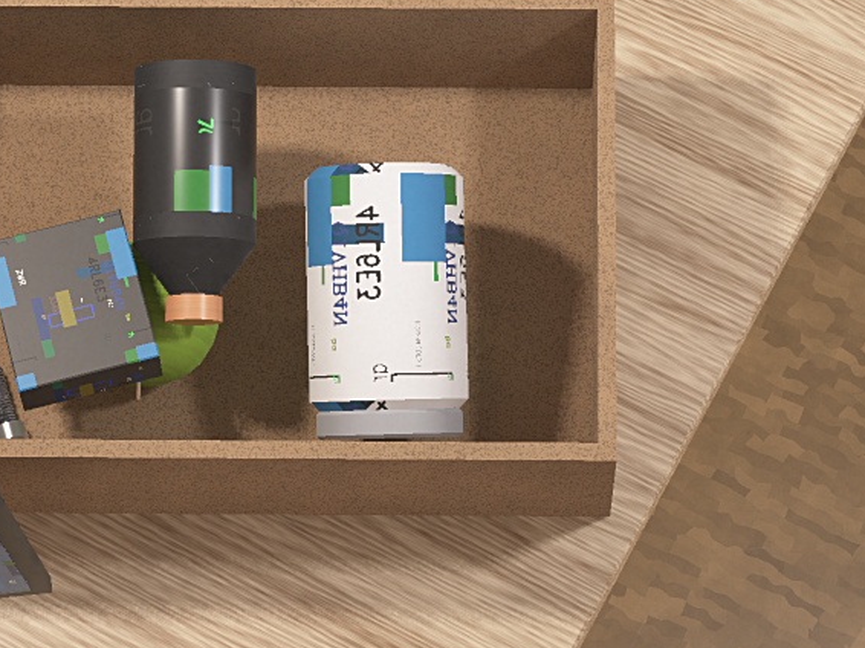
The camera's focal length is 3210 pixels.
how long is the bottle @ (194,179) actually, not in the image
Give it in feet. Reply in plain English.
Somewhere around 0.5 ft.
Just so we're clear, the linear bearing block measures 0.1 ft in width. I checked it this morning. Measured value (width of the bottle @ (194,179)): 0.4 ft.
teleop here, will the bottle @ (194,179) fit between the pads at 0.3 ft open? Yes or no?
no
